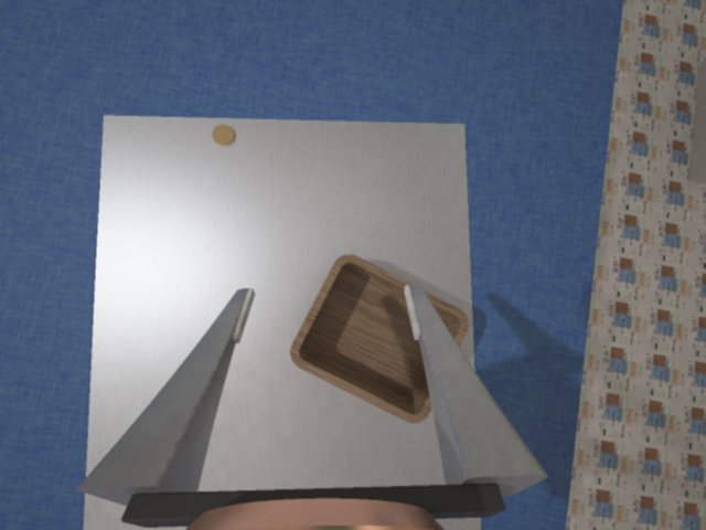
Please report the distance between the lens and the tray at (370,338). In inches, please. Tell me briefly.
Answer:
The distance from the camera to the tray at (370,338) is 10 inches.
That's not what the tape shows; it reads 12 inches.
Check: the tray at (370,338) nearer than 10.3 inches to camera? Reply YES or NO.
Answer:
NO.
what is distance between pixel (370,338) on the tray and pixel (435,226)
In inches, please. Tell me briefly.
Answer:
Measured point to point, pixel (370,338) on the tray and pixel (435,226) are 5.8 inches apart.
